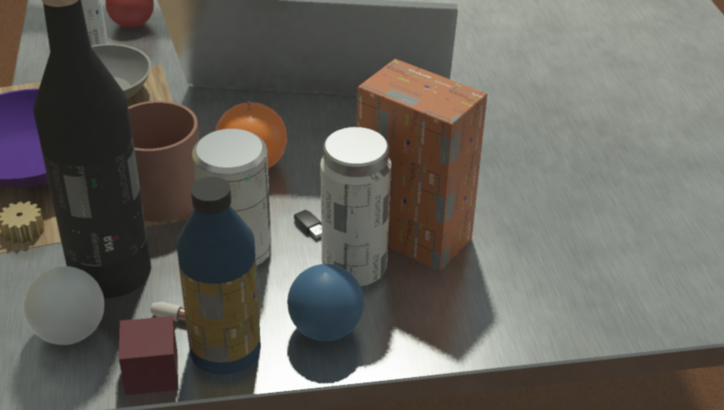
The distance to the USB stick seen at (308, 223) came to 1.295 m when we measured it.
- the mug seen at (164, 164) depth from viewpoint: 1.256 m
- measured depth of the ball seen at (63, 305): 1.095 m
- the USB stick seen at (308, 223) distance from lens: 1.295 m
